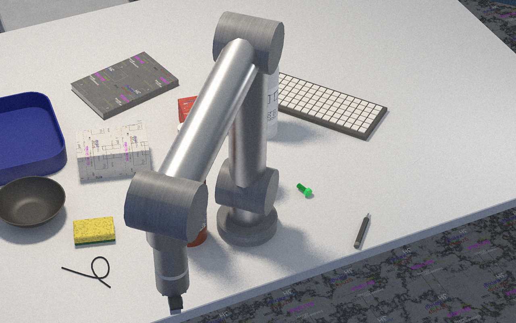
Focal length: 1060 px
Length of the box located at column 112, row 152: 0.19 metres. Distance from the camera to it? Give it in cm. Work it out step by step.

Real span ≈ 19.0 cm (given)
Opposite edges: (77, 155), (149, 148)
Span in the image = √((149 − 77)² + (155 − 148)²) = 72 px
Depth = focal length × real span ÷ span in the image = 1060 × 19.0 ÷ 72 = 279.7 cm
